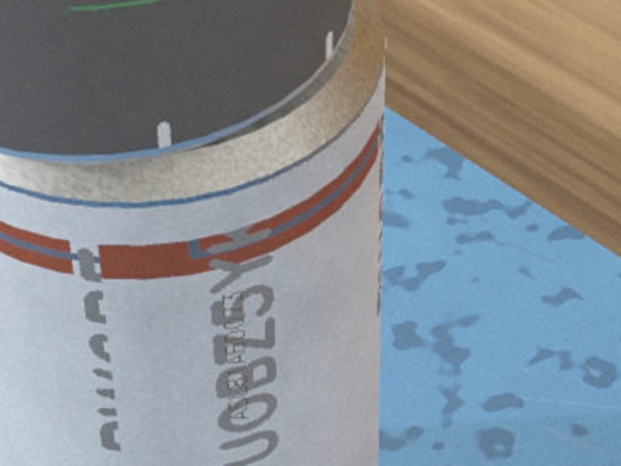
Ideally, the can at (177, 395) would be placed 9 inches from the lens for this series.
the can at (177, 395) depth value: 10.9 inches.
